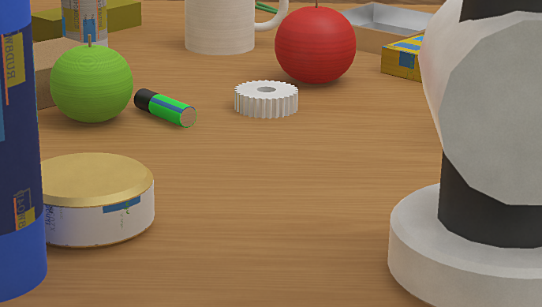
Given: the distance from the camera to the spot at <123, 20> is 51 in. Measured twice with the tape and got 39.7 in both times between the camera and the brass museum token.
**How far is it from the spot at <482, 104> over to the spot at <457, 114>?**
0.6 in

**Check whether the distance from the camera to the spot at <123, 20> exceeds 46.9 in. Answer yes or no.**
Yes

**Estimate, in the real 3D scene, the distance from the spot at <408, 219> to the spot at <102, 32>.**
23.9 in

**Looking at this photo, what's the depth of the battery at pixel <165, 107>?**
37.8 in

